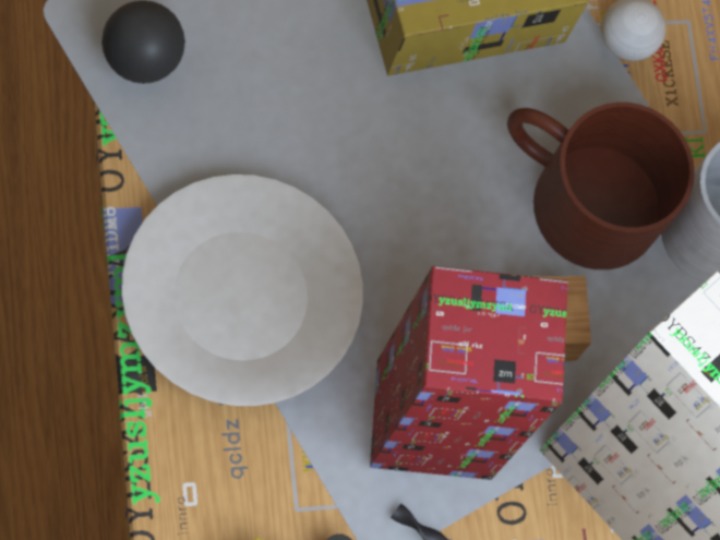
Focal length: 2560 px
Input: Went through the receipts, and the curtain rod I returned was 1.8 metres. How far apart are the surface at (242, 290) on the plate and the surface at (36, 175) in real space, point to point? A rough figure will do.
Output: That's roughly 0.9 metres.
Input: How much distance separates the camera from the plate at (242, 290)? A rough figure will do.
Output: The plate at (242, 290) sits about 1.6 metres away.
